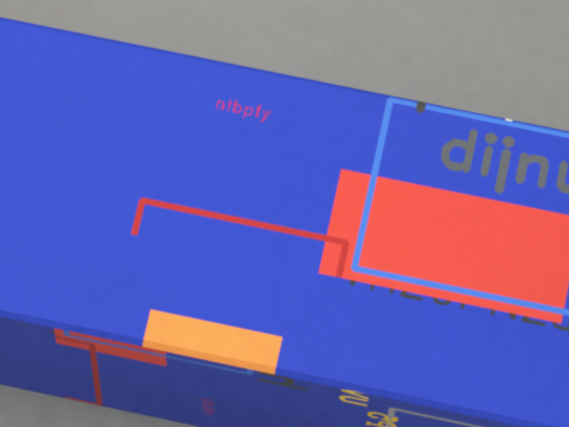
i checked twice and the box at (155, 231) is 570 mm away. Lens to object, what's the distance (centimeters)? 57 cm
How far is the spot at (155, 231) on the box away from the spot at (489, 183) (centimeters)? 6.3 cm
